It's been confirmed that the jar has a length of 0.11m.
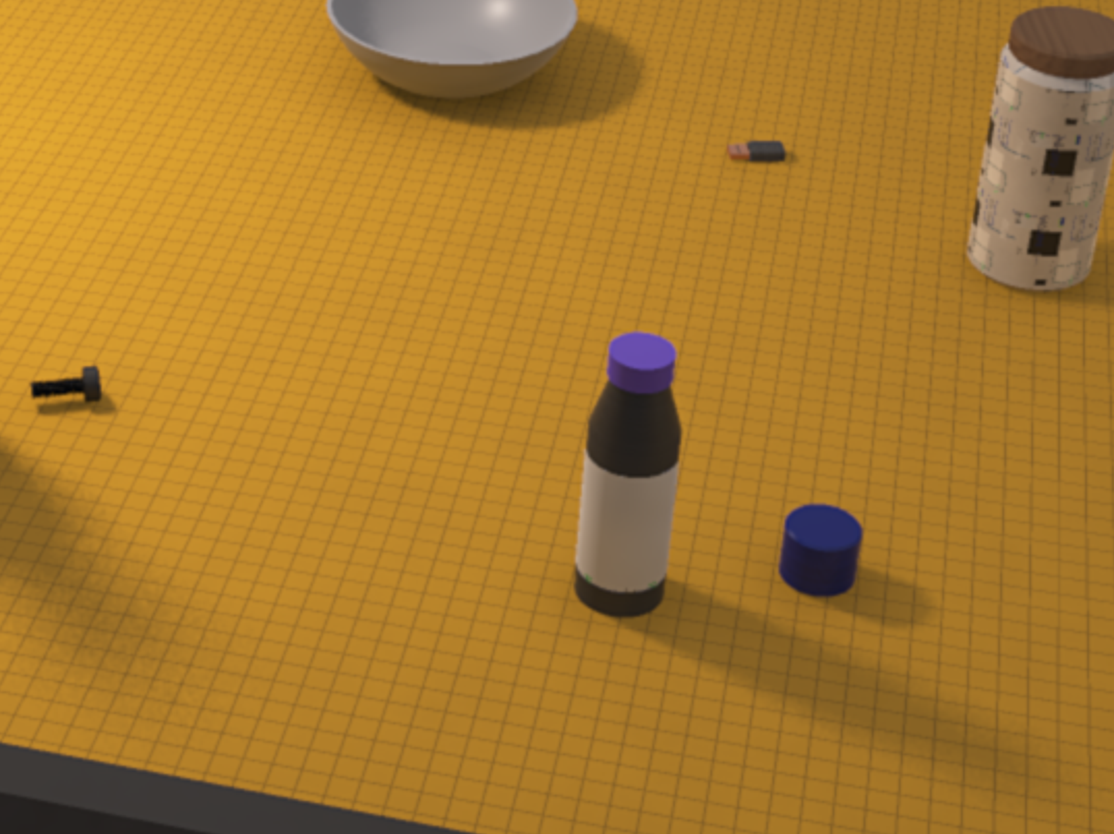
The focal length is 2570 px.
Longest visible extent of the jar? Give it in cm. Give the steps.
Physical span = 11.0 cm (from the question)
No estimate is needed, so the answer is 11.0 cm.
